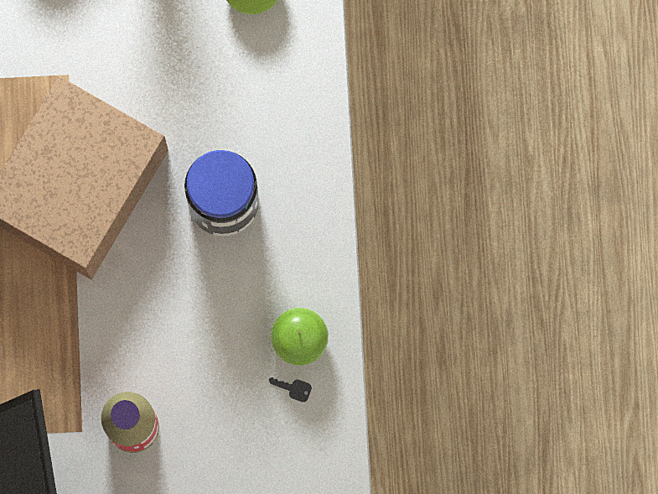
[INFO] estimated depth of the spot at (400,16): 14ft.
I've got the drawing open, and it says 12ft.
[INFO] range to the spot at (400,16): 12ft.
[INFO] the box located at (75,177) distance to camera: 9ft.
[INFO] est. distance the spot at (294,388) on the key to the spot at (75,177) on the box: 1ft.
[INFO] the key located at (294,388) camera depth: 9ft.
